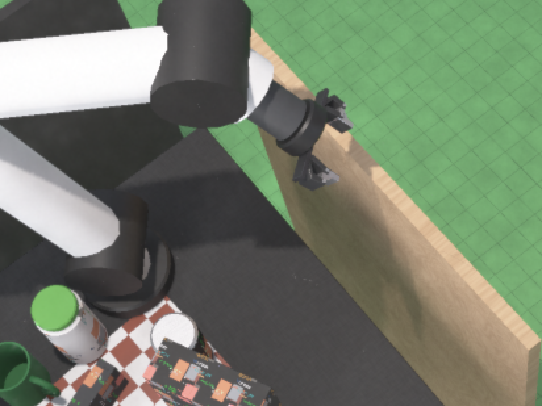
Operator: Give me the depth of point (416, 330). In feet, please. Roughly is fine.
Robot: Roughly 7 feet
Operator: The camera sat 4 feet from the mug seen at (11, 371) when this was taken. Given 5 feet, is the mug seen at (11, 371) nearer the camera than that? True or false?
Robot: True
